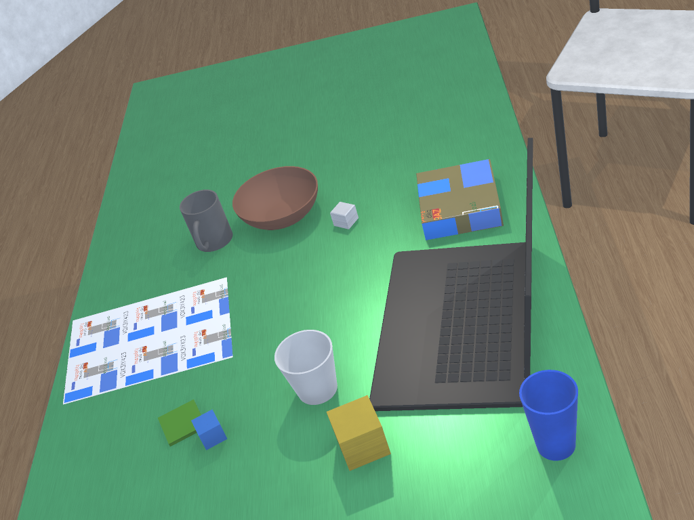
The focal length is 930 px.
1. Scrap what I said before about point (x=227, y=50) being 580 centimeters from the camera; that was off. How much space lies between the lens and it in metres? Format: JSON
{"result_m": 4.26}
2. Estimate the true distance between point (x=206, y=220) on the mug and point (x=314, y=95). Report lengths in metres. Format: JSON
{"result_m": 0.53}
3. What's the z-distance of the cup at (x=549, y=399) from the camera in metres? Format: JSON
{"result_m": 1.26}
